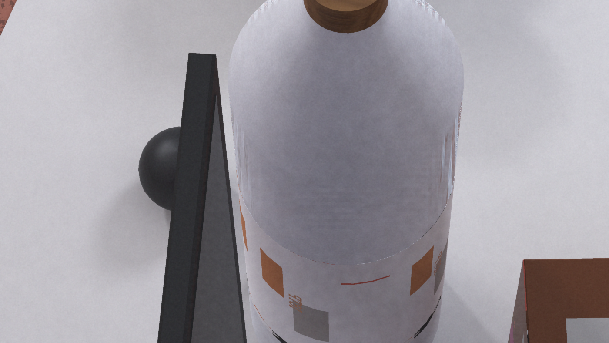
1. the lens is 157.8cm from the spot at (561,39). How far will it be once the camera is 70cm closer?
87.8cm
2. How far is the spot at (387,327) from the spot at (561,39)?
About 29.3cm
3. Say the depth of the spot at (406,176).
About 119.7cm
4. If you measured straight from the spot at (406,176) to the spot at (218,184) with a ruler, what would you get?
About 23.3cm
